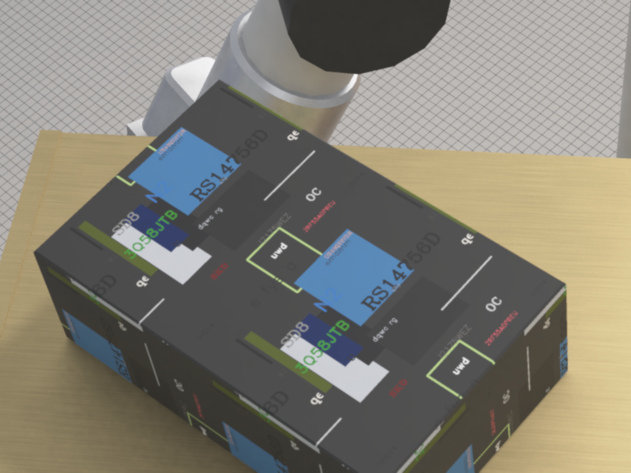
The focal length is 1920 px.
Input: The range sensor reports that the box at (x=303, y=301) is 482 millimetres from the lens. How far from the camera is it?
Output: 482 millimetres
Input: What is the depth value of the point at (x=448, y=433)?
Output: About 464 millimetres
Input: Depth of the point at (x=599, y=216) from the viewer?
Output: About 538 millimetres
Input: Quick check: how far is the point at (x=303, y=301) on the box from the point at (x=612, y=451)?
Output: About 89 millimetres
